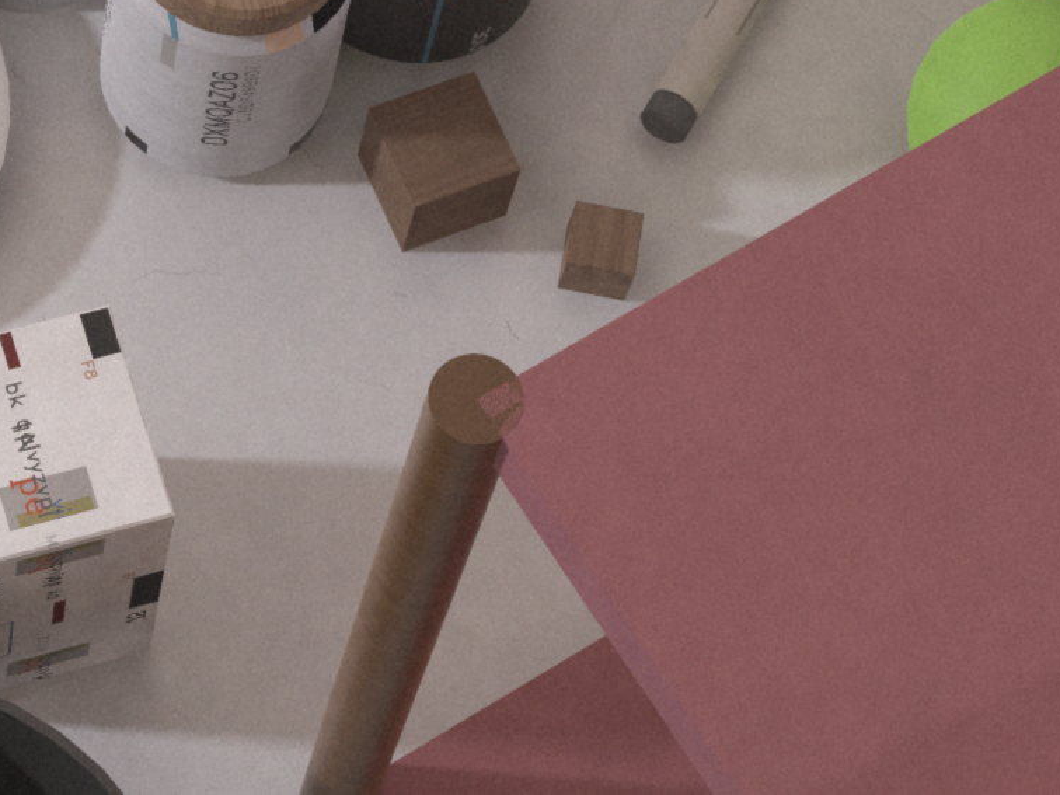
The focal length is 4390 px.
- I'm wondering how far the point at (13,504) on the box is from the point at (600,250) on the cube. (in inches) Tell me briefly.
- Close to 9.1 inches.
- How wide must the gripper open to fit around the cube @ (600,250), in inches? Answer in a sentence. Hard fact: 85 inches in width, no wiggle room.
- That 85 inches doesn't fit this picture. I'd estimate 0.9 inches.
